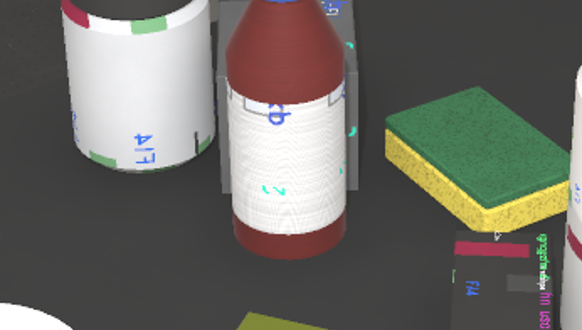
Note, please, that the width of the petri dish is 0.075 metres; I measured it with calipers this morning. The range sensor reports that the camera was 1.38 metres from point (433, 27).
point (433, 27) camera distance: 1.38 metres.
